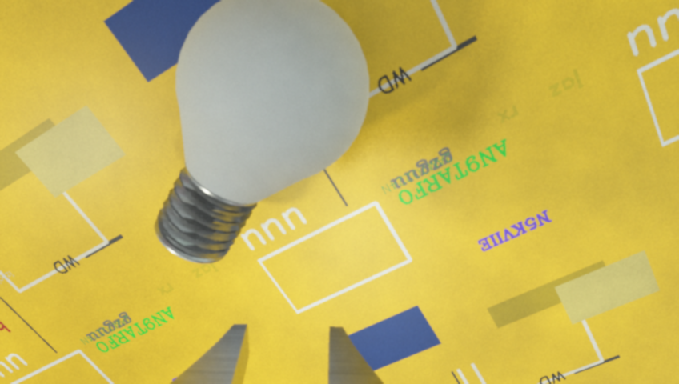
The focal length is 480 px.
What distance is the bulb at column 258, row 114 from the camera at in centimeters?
About 11.2 cm.
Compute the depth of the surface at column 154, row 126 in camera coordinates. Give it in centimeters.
It's about 17.1 cm away.
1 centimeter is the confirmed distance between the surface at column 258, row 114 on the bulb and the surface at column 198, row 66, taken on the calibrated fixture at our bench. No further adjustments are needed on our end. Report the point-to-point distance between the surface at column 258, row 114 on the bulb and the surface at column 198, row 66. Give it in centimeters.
I get 1 cm.
